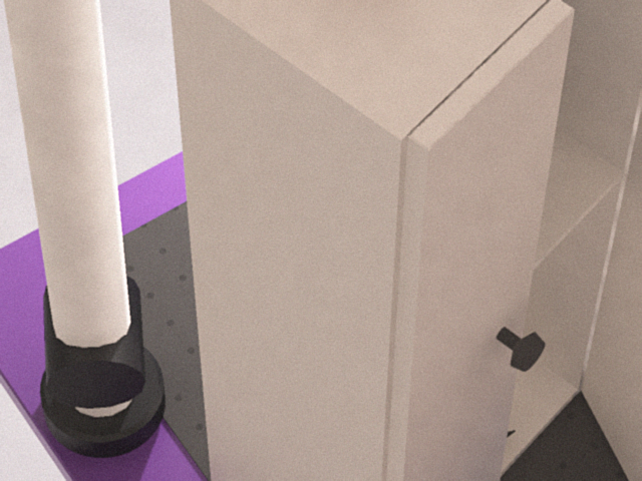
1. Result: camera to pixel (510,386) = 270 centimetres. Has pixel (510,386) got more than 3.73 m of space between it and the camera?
No
